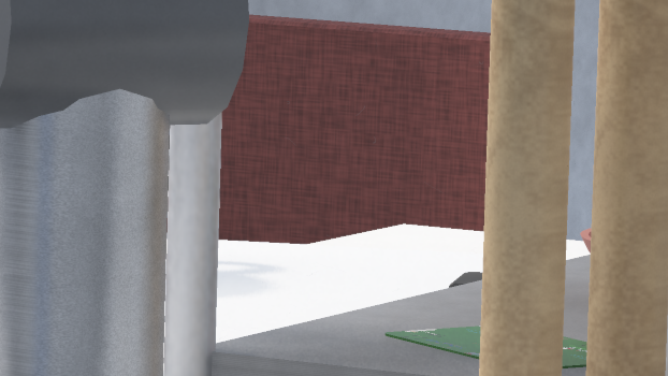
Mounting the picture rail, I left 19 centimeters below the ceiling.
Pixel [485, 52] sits 506 centimeters from the camera.
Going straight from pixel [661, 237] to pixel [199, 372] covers 19 centimeters.
